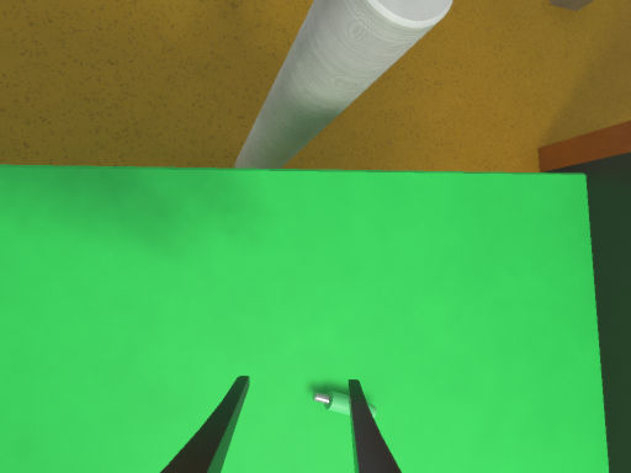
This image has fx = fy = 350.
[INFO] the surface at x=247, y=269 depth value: 21.8 cm
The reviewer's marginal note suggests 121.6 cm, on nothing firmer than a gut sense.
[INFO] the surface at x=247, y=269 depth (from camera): 21.8 cm
